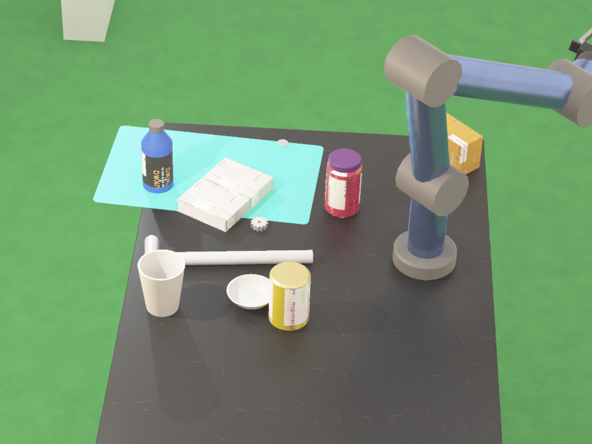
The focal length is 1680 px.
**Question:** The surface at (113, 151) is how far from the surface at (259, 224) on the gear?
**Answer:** 39 cm or so.

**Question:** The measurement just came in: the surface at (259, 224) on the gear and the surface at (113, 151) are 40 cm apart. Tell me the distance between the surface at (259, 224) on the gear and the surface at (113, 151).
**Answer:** 40 cm

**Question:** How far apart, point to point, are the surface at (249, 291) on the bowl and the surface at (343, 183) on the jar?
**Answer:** It comes to 31 cm.

